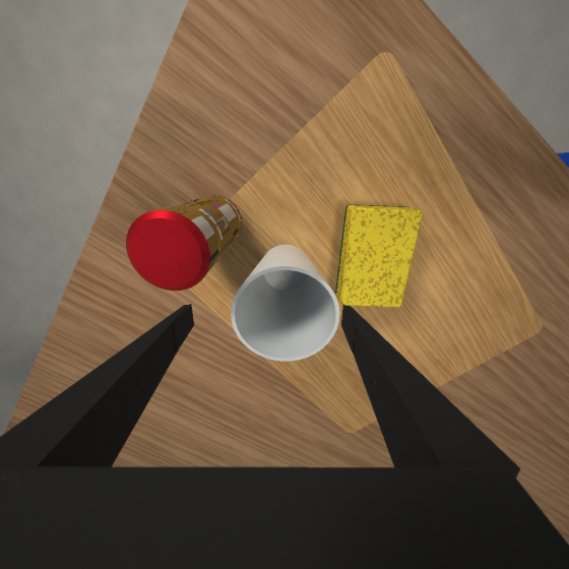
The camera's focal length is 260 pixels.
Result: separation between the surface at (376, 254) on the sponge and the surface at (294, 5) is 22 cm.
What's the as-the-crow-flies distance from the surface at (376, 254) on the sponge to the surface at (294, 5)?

22 cm.

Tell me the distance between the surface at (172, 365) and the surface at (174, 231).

26.6 cm.

